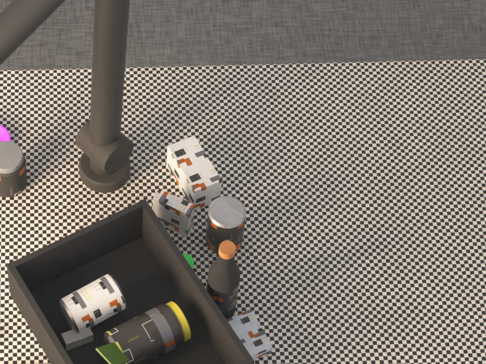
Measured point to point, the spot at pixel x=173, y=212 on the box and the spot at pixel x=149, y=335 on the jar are 0.9 ft apart.
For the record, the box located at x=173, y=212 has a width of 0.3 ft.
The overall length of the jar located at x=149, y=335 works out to 0.5 ft.
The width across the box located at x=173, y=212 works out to 0.3 ft.
